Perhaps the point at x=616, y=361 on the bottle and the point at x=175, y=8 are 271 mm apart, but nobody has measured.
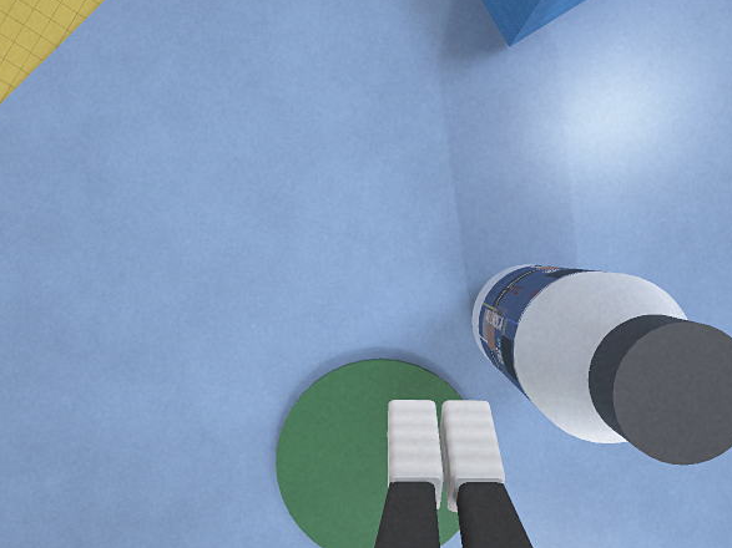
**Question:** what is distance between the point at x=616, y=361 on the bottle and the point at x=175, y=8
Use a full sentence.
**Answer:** The direct distance between the point at x=616, y=361 on the bottle and the point at x=175, y=8 works out to 214 mm.

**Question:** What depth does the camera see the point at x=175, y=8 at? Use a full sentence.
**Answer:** The range from the camera to the point at x=175, y=8 is 223 mm.

